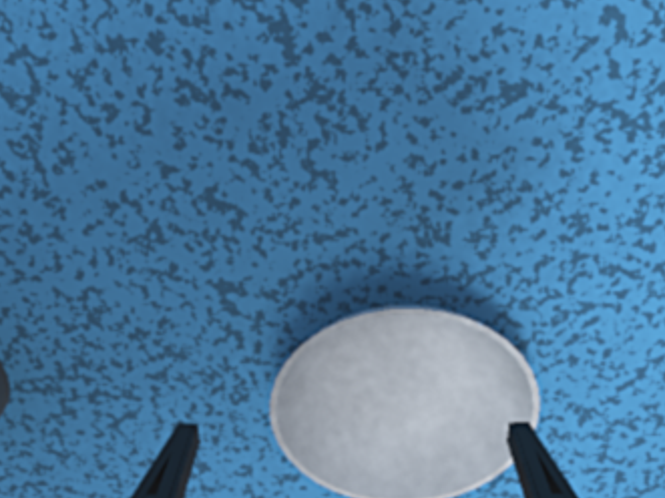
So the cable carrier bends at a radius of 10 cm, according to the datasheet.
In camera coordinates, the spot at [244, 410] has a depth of 34.3 cm.
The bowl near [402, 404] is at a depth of 33 cm.
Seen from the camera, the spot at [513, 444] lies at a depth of 12.6 cm.
